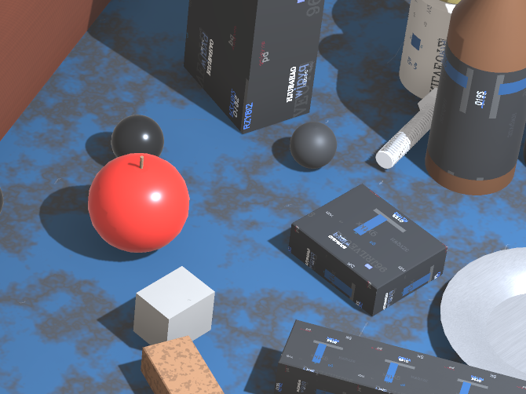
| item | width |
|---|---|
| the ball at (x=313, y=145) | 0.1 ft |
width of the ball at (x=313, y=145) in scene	0.1 ft
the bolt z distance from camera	5.5 ft
